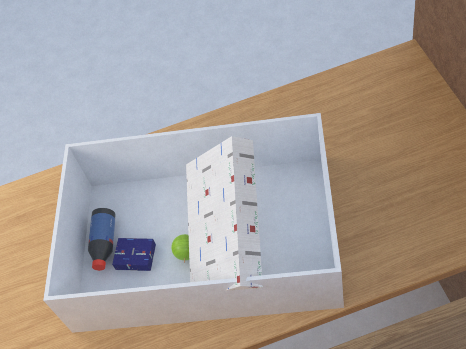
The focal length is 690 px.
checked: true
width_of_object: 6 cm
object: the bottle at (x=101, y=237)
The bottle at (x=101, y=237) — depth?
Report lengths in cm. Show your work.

True size = 6.0 cm, as given
Opposite edges: (89, 237), (113, 240)
Size in the image = √((113 − 89)² + (240 − 237)²) = 24 px
Depth = focal length × true size ÷ size in the image = 690 × 6.0 ÷ 24 = 172.5 cm
